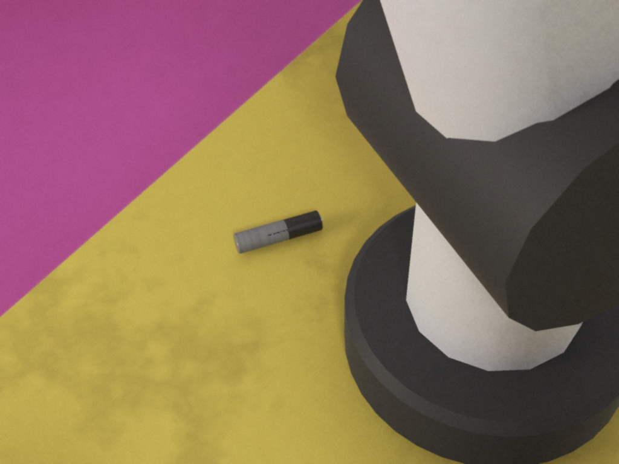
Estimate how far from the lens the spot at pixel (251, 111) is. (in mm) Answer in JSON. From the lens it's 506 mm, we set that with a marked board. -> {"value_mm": 506}
